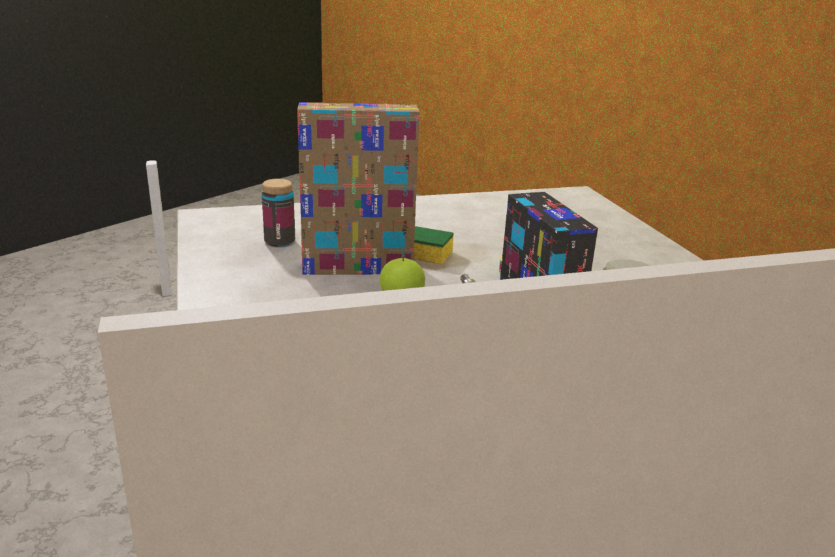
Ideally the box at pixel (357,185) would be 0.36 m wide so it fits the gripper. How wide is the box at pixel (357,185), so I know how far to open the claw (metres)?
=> 0.2 m
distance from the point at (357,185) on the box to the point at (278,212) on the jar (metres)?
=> 0.21 m
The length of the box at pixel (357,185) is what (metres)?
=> 0.3 m
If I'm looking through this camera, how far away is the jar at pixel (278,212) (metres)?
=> 1.38 m
